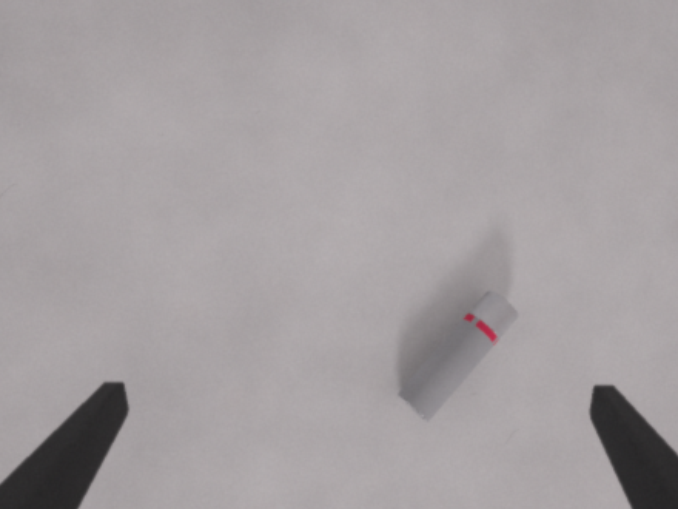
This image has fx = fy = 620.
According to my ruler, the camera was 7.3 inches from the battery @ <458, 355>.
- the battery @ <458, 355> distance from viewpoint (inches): 7.3
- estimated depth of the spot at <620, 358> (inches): 8.1
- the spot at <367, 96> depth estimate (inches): 7.9
